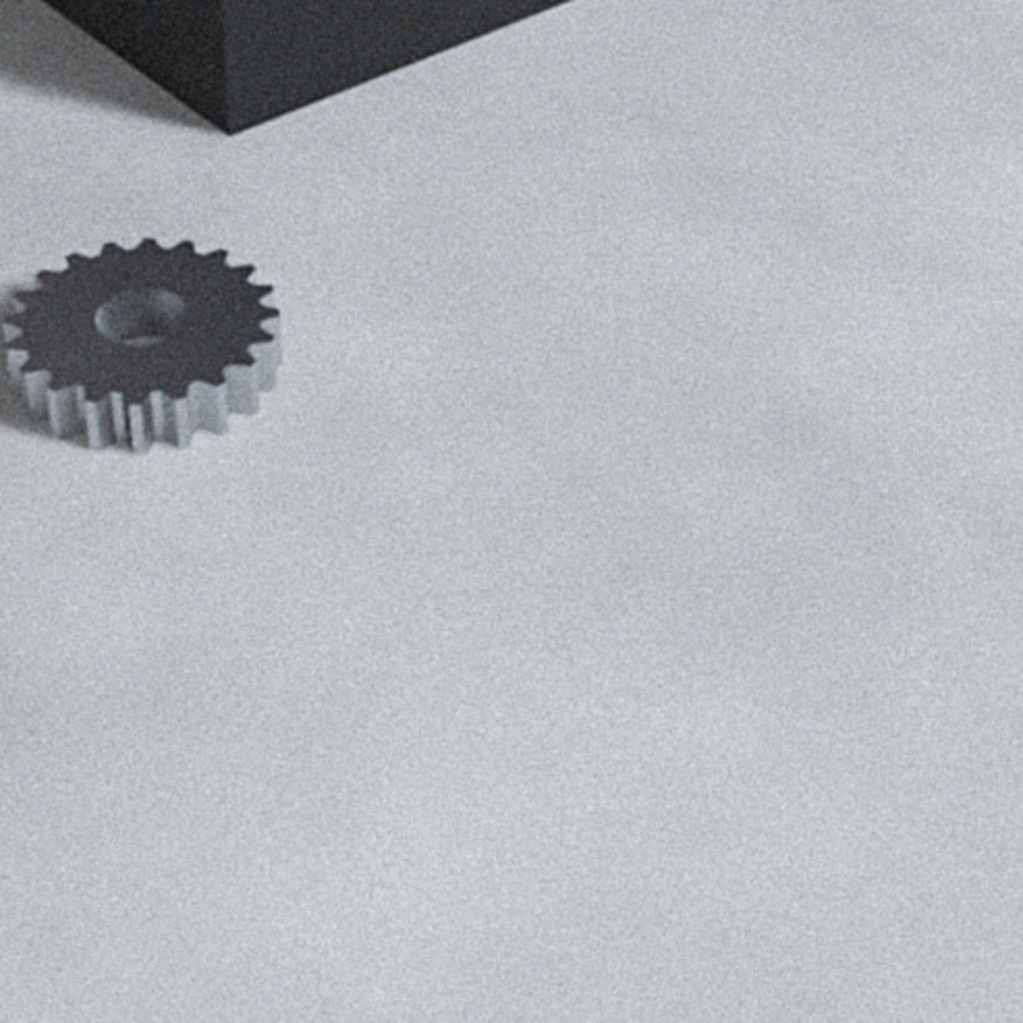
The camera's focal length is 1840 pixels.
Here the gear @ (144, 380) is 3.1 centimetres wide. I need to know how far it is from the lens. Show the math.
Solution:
True size = 3.1 cm (from the question)
Edge pixels: (9, 361), (279, 329)
Apparent size = sqrt((279 - 9)^2 + (361 - 329)^2) = 272 px
Distance = focal length * true size / apparent size = 1840 * 3.1 / 272 = 21.0 cm
